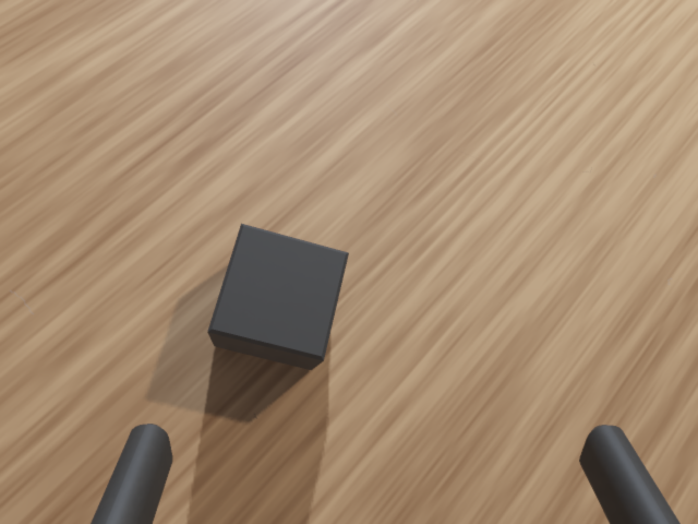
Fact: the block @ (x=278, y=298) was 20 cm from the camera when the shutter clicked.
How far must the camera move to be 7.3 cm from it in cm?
12.7 cm

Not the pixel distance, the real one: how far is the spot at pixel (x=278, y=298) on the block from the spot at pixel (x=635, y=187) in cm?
22.2 cm

